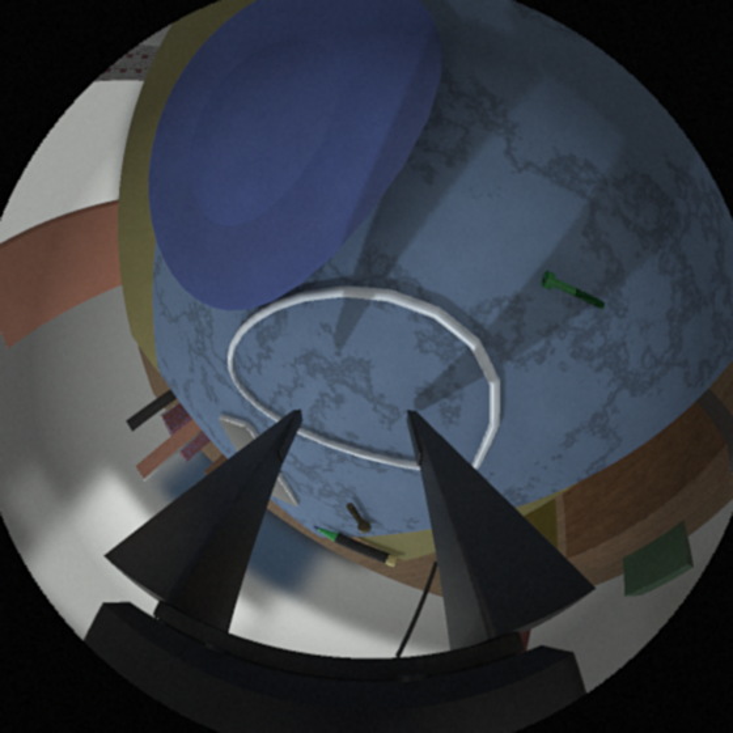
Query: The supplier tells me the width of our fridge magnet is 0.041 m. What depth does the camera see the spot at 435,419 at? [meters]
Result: I'd estimate 0.138 m.
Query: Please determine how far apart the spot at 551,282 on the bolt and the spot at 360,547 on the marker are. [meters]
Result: Estimated: 0.363 m.
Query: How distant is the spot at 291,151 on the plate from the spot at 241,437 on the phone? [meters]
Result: roughly 0.279 m
